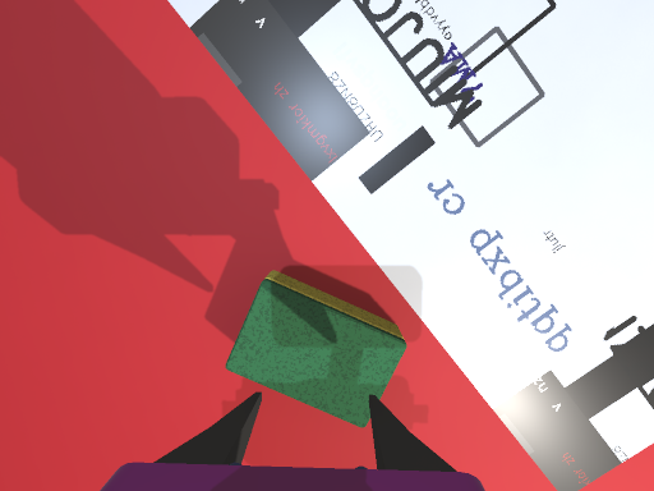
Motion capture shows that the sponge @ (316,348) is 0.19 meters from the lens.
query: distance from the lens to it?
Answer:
0.19 meters
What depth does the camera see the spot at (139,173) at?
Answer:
0.208 meters
